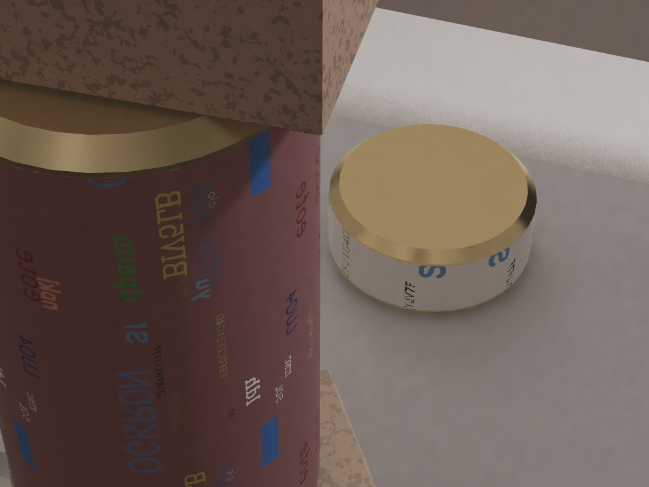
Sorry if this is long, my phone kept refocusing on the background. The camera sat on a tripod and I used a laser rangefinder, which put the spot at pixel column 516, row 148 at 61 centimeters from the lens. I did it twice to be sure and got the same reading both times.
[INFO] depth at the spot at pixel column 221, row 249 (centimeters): 20.6
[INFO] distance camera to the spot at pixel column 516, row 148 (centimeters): 61
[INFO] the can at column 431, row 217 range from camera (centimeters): 51.2
